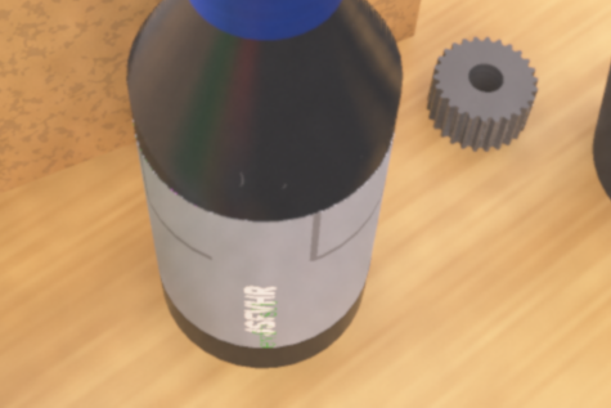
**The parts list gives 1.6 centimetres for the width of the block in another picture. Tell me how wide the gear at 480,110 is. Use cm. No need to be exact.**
3

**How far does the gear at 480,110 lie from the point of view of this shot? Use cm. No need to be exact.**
31

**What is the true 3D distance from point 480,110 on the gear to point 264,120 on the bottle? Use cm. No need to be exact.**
13

